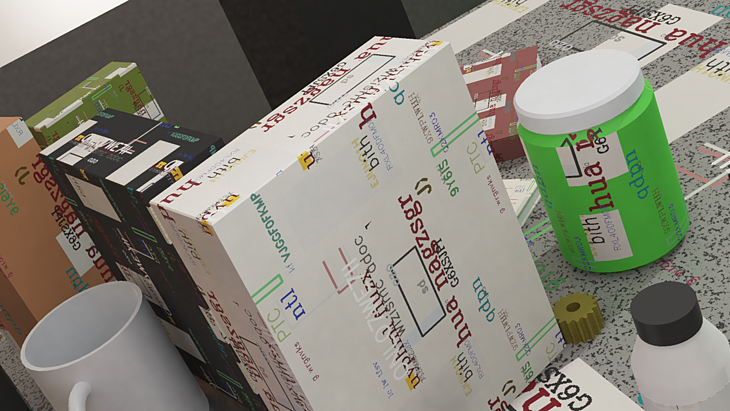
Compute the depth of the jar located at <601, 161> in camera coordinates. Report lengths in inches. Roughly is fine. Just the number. 25
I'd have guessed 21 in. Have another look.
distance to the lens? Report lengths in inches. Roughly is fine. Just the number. 25
